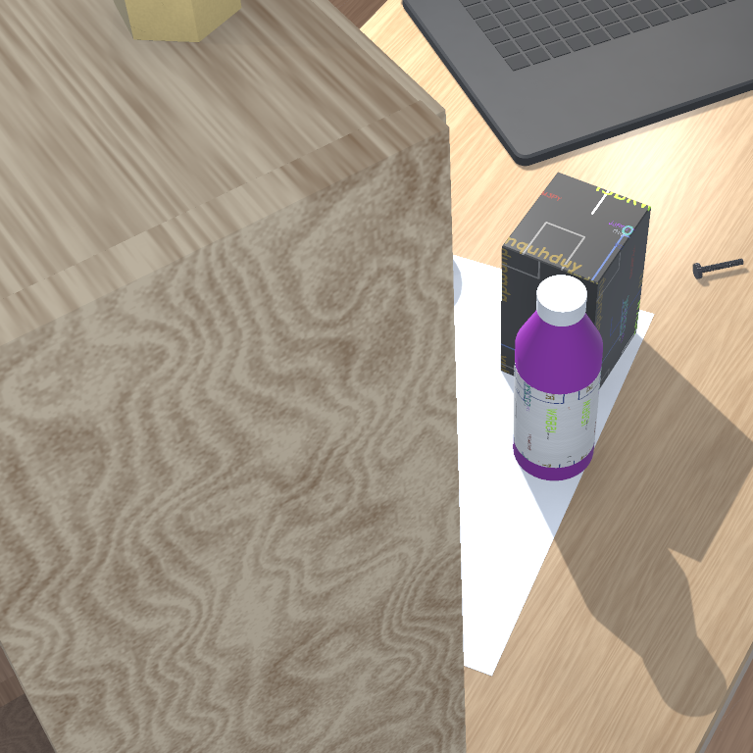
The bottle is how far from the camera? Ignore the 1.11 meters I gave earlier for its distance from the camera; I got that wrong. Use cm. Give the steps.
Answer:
Real size ≈ 5.2 cm
Edges: (515, 376), (599, 379)
Size in the image = √((599 − 515)² + (379 − 376)²) = 84 px
Focal length ≈ 1510 px
Depth = focal length × real size ÷ size in the image = 1510 × 5.2 ÷ 84 = 93.5 cm
